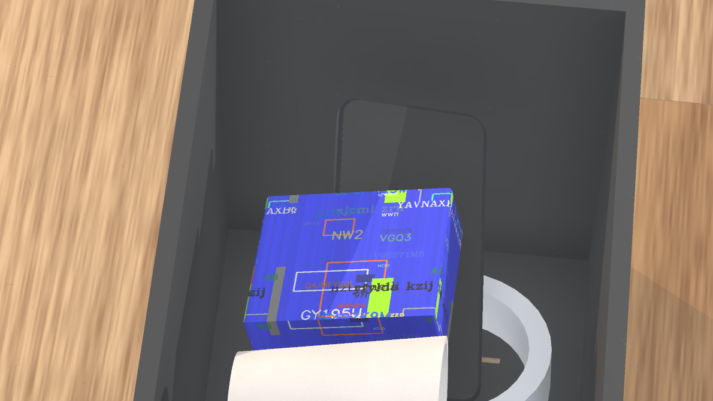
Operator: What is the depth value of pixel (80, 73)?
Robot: roughly 2.6 meters
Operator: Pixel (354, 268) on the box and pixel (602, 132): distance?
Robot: roughly 0.17 meters
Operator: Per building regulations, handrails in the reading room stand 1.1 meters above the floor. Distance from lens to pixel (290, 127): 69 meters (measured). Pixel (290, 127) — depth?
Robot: Roughly 1.45 meters. The 69 meters figure must have the wrong number or unit.
